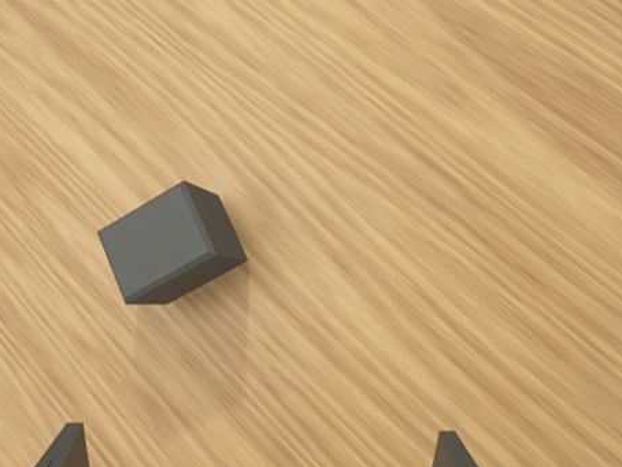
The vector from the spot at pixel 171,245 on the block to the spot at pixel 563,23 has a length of 5 in.
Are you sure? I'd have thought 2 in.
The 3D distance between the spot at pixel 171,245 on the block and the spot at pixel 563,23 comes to 5 in.
